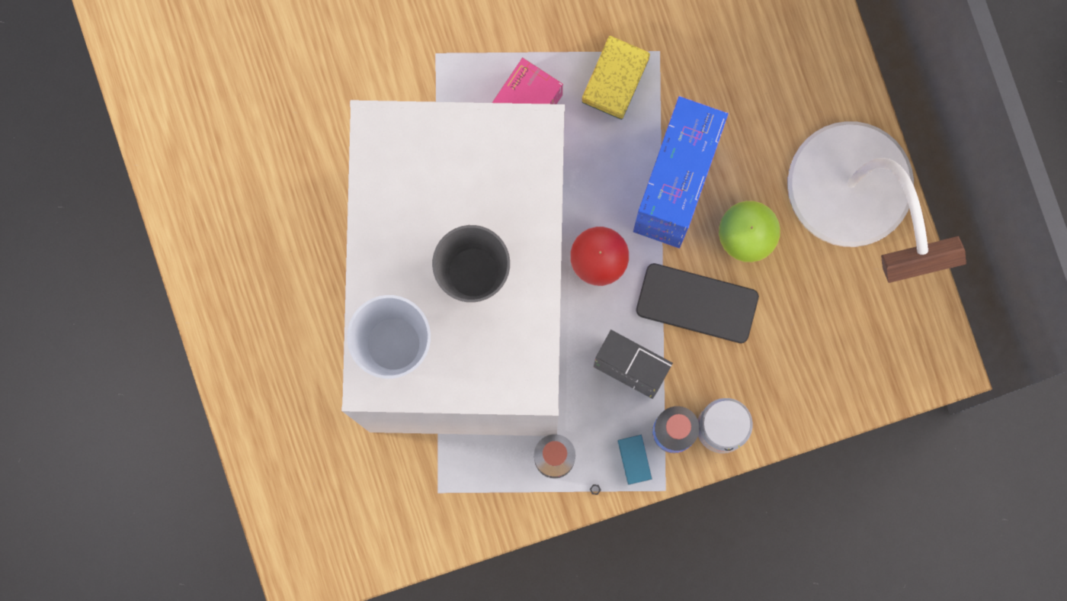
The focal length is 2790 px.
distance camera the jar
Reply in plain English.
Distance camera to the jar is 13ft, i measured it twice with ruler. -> That's given as 13ft.
